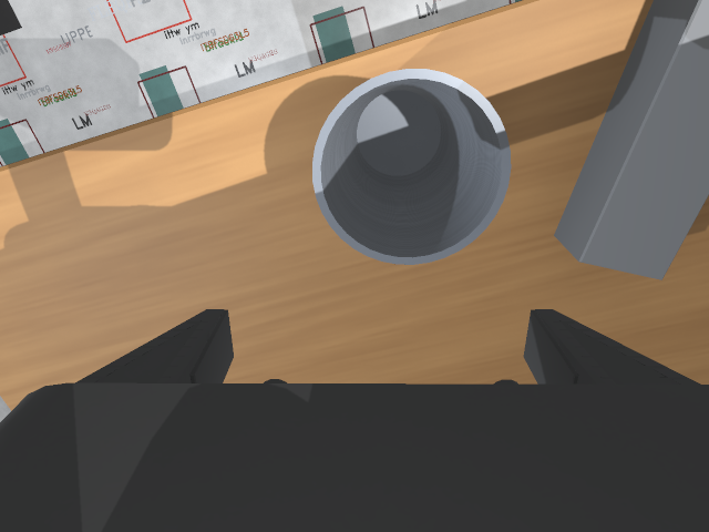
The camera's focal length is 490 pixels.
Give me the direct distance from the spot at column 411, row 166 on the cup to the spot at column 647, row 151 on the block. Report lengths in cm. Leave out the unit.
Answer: 10
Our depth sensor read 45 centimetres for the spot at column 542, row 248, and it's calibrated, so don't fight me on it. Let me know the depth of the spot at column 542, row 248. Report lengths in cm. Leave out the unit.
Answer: 45
